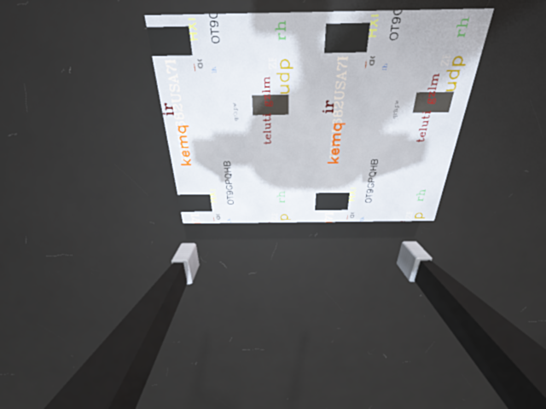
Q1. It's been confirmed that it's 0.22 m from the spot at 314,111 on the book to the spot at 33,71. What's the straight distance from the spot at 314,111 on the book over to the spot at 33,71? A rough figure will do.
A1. 0.22 m

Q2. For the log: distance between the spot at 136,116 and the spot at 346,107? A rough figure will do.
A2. 0.17 m

